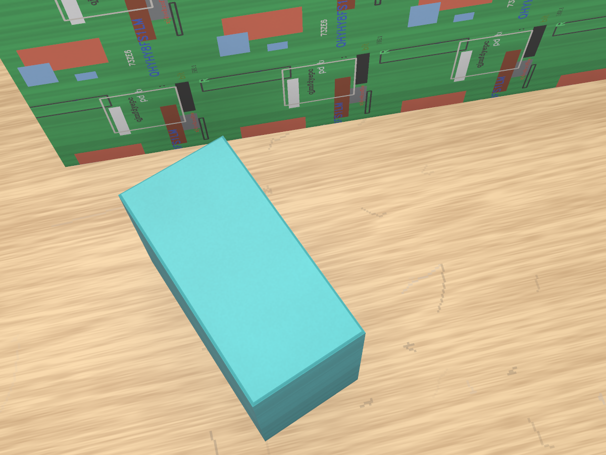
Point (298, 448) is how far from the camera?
25.6cm
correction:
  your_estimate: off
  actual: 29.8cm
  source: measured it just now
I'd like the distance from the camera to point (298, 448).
29.8cm
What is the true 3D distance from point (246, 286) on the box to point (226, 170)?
4.3cm
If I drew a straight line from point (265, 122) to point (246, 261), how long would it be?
9.9cm
